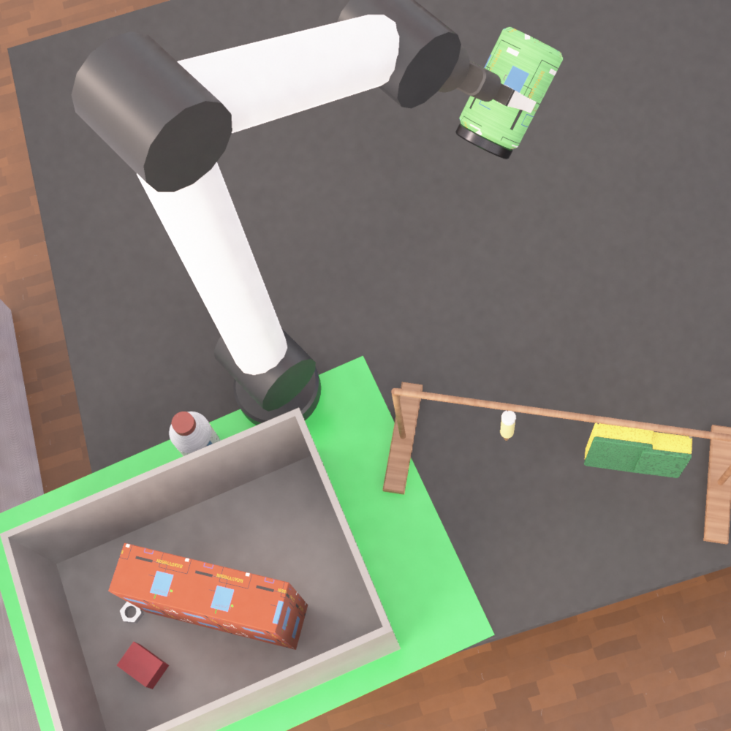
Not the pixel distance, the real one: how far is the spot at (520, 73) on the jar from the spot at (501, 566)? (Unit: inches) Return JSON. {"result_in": 25.1}
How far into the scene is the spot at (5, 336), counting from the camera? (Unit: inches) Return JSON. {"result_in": 97.9}
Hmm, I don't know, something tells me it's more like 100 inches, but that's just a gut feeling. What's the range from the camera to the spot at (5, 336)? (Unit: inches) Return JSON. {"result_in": 97.9}
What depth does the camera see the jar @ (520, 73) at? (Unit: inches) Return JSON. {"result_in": 52.4}
